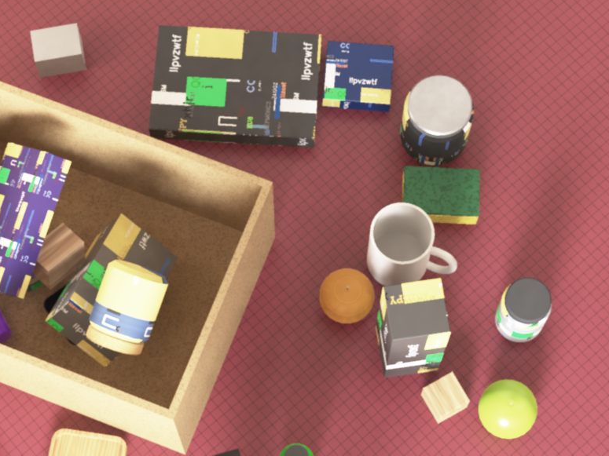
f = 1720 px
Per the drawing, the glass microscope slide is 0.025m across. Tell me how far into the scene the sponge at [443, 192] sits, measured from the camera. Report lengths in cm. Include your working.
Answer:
Real size ≈ 9.7 cm
Edge pixels: (402, 193), (478, 196)
Apparent size = sqrt((478 - 402)^2 + (196 - 193)^2) = 76 px
Distance from the camera = focal length * real size / apparent size = 1720 * 9.7 / 76 = 219.5 cm
